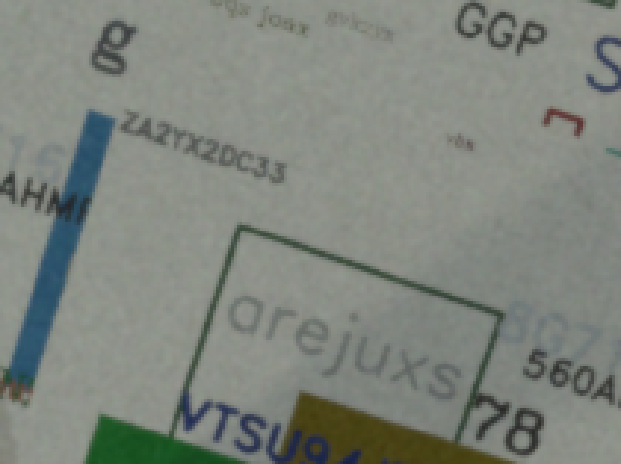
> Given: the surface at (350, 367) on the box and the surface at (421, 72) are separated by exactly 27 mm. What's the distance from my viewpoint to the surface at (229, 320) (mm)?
104 mm
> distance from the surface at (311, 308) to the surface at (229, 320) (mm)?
8 mm
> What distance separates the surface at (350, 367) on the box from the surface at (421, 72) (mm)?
27 mm
